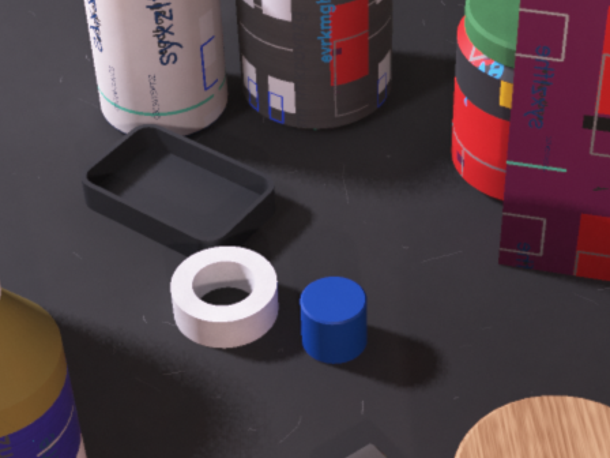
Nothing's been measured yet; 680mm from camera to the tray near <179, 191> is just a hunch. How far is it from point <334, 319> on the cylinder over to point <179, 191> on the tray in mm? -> 153
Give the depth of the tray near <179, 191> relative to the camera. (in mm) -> 842
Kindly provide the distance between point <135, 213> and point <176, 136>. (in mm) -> 62
